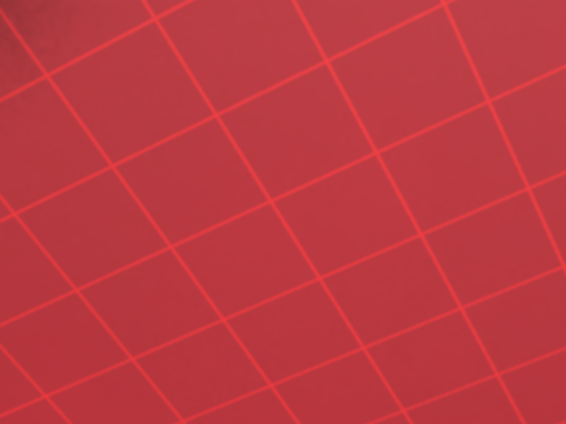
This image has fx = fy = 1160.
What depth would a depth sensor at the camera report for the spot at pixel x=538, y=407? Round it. 6 inches
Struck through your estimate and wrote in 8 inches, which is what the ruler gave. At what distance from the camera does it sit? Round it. 8 inches
